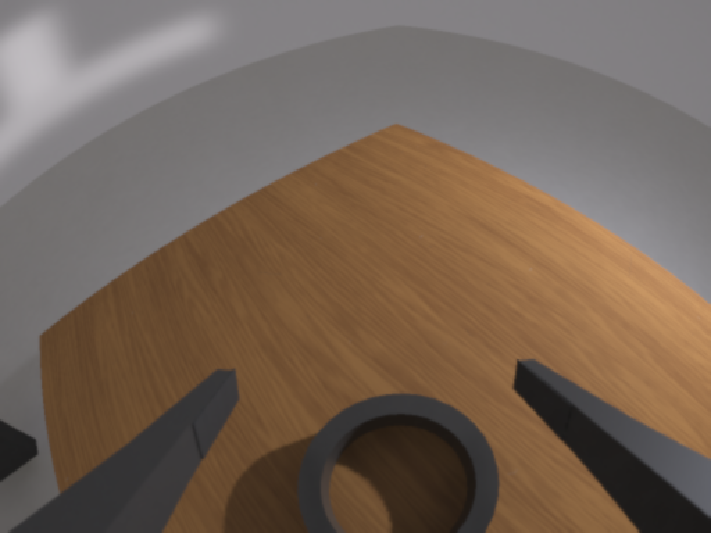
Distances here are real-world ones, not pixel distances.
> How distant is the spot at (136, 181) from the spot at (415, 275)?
I get 242 centimetres.
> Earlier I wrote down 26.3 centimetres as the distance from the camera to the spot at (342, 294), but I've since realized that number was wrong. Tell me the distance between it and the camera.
The spot at (342, 294) sits about 25.3 centimetres away.
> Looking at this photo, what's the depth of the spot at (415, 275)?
Maybe 25.8 centimetres.
